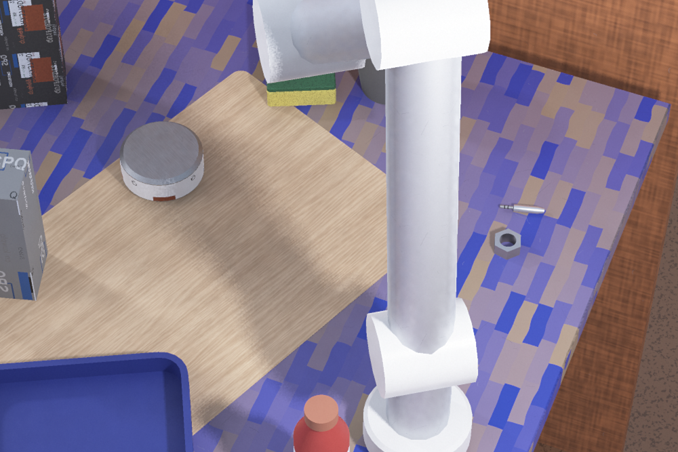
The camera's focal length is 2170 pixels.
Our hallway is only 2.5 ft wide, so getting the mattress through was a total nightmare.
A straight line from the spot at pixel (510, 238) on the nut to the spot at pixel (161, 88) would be 1.4 ft long.
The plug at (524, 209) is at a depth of 7.2 ft.
